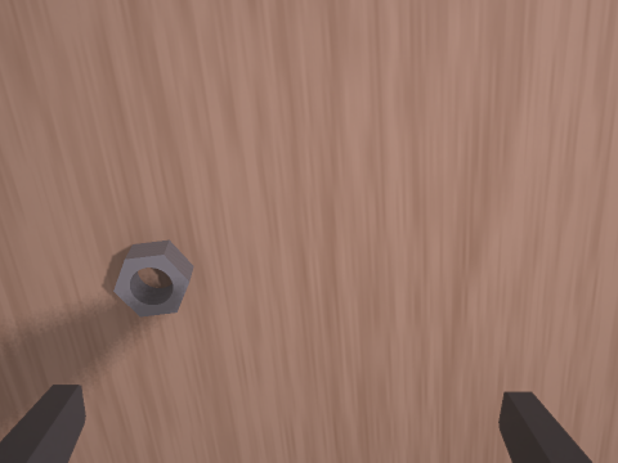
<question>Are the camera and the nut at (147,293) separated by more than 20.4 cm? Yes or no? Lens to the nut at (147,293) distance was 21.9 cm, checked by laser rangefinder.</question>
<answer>yes</answer>
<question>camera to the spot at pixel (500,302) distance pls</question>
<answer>23.5 cm</answer>
